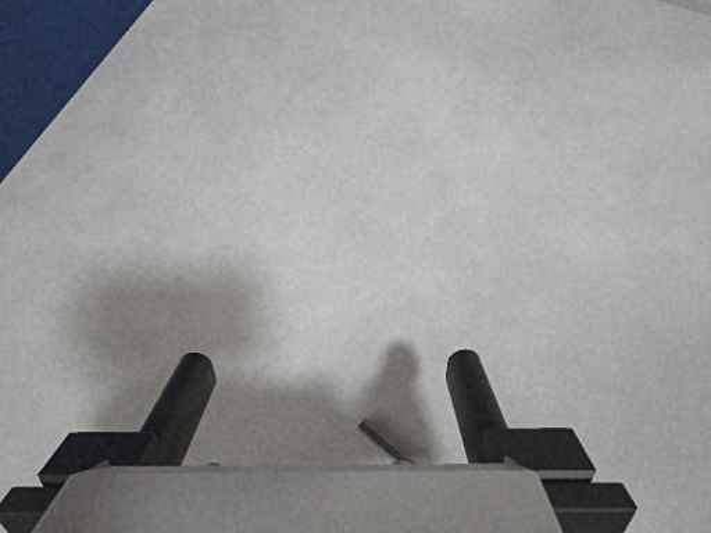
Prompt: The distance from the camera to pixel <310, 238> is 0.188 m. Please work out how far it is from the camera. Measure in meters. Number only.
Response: 0.188

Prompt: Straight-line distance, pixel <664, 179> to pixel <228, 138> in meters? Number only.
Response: 0.217

